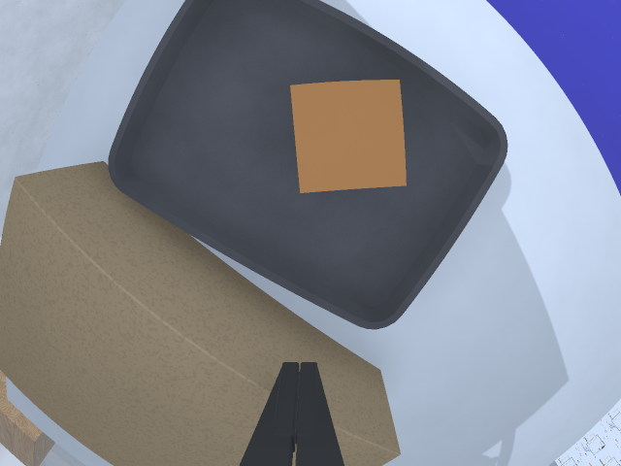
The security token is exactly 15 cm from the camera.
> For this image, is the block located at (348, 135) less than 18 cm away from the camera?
yes
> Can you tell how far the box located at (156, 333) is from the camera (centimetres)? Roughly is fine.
12 cm.
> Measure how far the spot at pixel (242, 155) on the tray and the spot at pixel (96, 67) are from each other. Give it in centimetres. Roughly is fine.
That's roughly 13 cm.
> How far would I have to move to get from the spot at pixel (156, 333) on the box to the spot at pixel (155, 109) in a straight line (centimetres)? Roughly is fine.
Somewhere around 13 cm.
